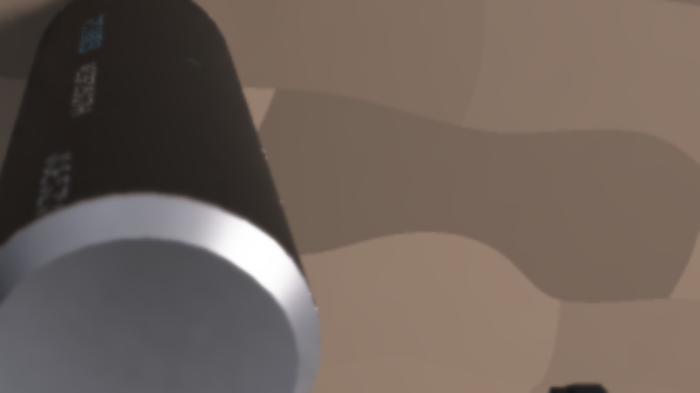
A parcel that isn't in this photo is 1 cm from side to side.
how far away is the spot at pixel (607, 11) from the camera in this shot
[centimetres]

~26.4 cm

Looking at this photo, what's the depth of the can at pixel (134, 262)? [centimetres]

~11.6 cm

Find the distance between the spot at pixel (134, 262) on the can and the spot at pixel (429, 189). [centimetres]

~16.9 cm

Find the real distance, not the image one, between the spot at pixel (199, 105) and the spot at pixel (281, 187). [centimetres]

~11.1 cm

